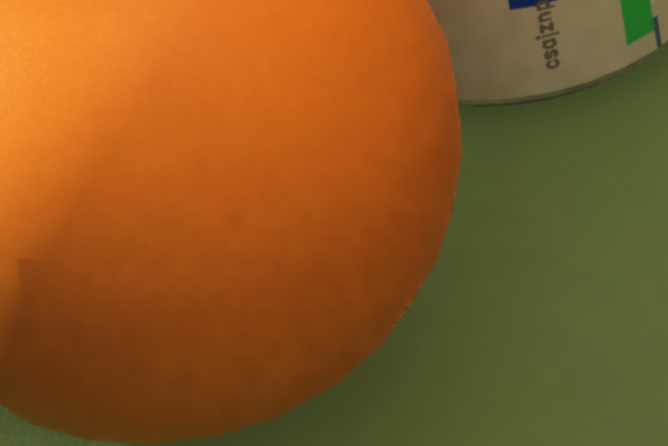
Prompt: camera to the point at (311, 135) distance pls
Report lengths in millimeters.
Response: 612 mm

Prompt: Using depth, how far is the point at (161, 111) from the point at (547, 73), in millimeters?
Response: 97 mm

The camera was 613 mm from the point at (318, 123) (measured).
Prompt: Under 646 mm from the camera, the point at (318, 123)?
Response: Yes

